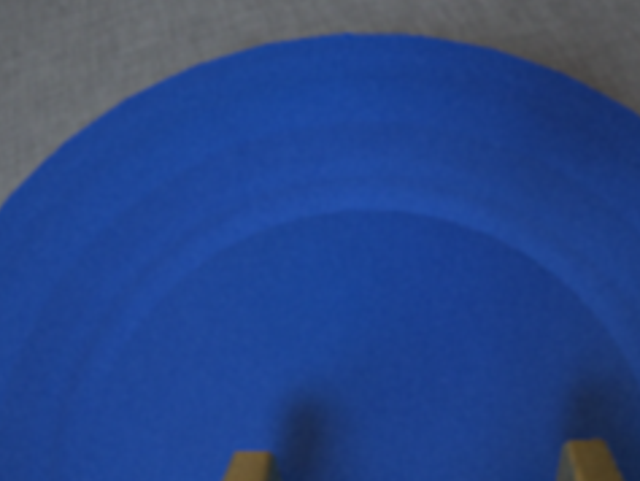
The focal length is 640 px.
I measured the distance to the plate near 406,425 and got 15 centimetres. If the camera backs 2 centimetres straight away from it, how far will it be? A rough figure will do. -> 17 centimetres
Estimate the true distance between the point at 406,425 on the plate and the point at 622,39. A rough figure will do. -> 16 centimetres
